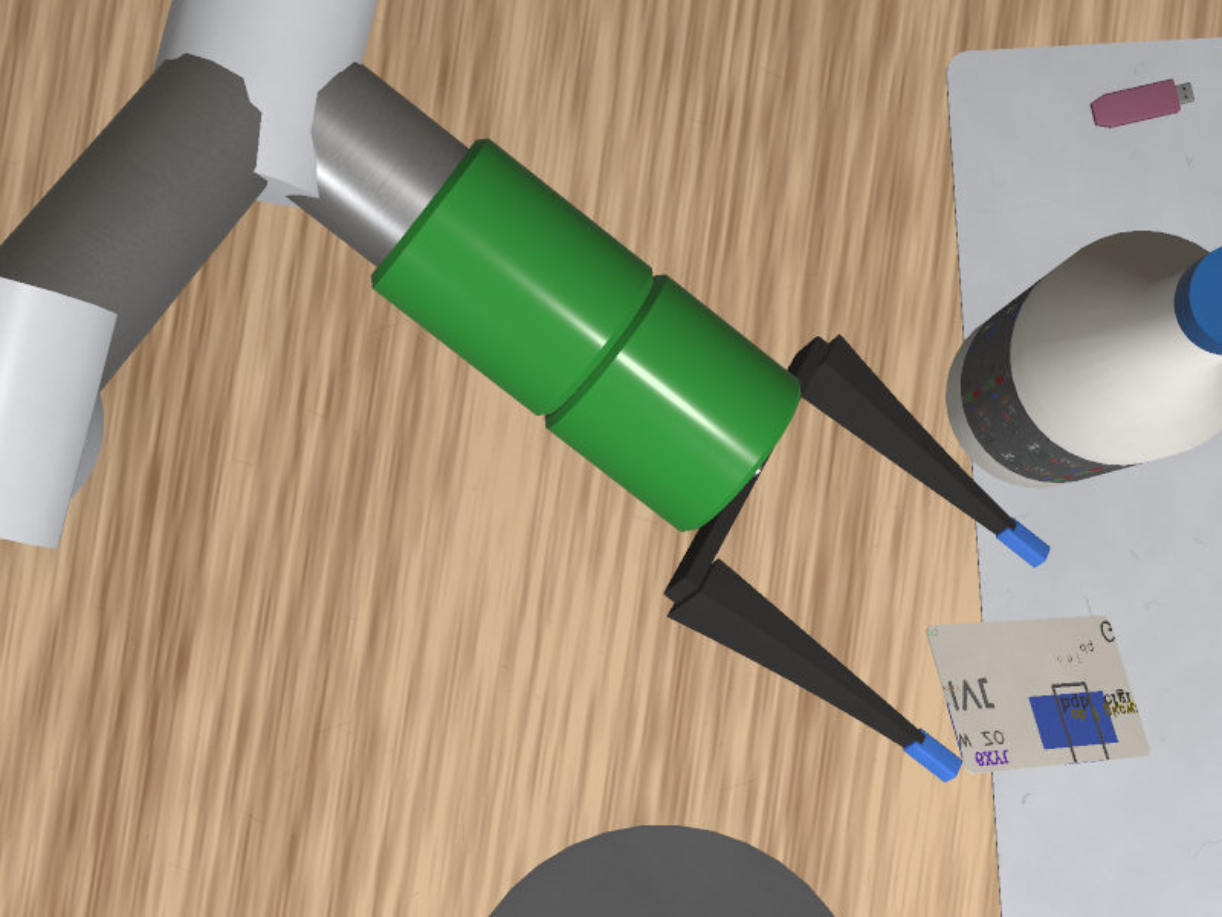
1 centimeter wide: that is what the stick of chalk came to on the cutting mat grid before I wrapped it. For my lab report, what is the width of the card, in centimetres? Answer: 5.4 cm
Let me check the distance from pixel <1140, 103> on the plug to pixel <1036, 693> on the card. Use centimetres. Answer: 27.8 cm
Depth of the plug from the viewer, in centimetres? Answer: 92.2 cm
